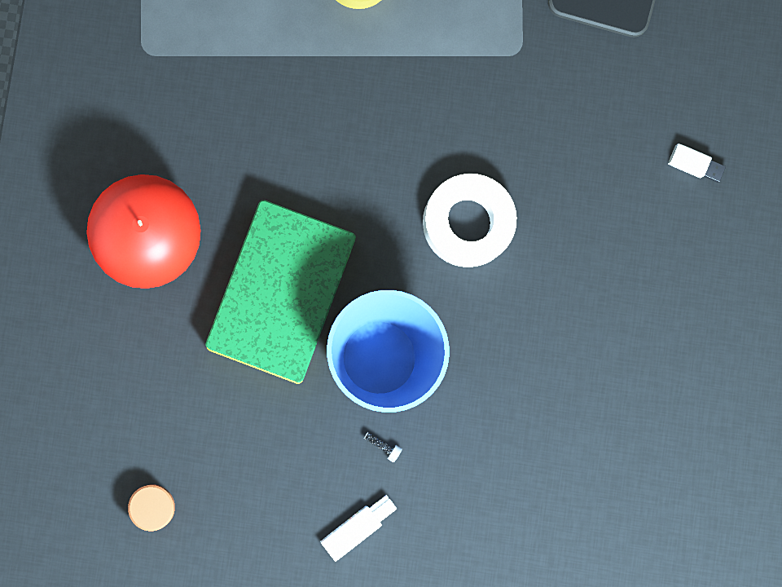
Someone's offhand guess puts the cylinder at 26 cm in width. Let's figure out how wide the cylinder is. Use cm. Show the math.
Depth: about 112.0 cm
Opposite edges: (128, 507), (174, 507)
Size in the image = 174 - 128 = 46 px
Focal length: about 1650 px
Actual size = depth * size in the image / focal length = 112.0 * 46 / 1650 = 3.1 cm
